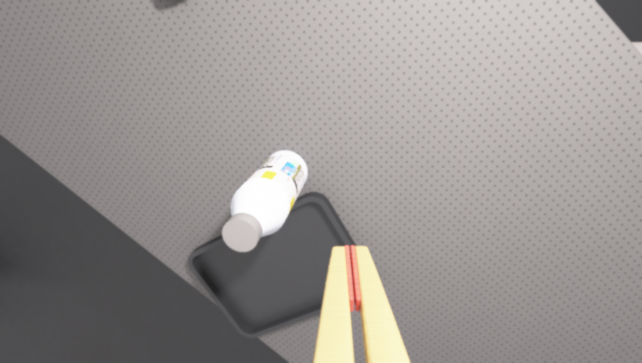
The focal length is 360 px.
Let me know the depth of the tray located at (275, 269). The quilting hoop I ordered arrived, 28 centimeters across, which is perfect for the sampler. The tray located at (275, 269) has a depth from the camera of 48.3 centimeters.
